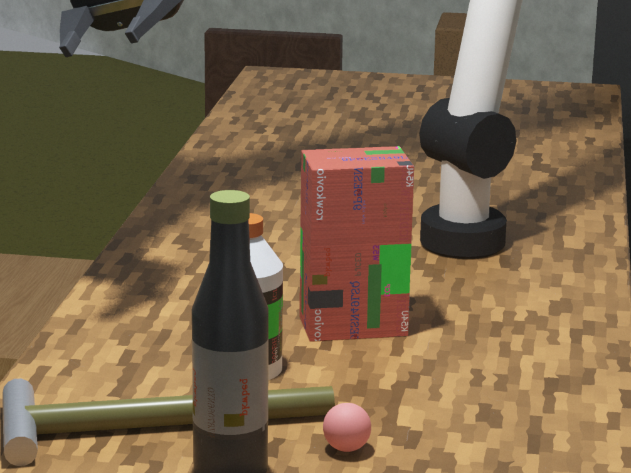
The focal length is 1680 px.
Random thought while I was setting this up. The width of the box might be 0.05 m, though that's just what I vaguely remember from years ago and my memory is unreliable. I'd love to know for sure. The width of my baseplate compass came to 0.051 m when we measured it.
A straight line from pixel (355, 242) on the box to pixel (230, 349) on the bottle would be 0.31 m long.
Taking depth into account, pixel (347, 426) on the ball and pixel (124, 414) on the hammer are 0.19 m apart.
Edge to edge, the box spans 0.1 m.
